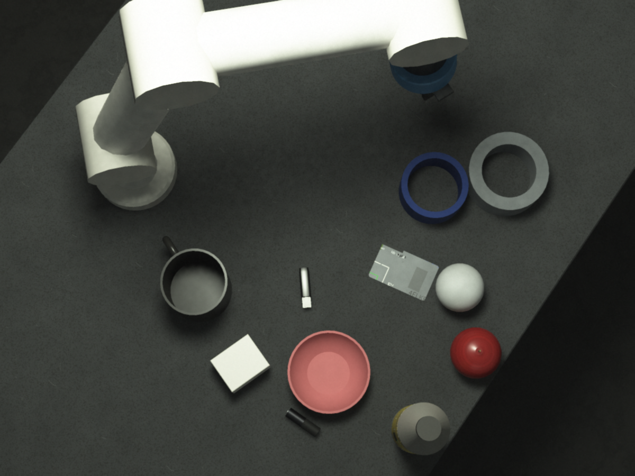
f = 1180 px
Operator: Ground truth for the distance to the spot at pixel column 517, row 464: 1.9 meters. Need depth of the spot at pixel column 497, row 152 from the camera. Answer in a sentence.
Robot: Along the camera's viewing axis, the spot at pixel column 497, row 152 is 1.38 meters out.
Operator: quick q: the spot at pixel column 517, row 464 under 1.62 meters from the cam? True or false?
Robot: false
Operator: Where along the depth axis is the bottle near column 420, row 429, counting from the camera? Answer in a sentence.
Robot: The depth of the bottle near column 420, row 429 is 1.17 meters.
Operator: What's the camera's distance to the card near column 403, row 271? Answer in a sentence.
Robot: Along the camera's viewing axis, the card near column 403, row 271 is 1.36 meters out.
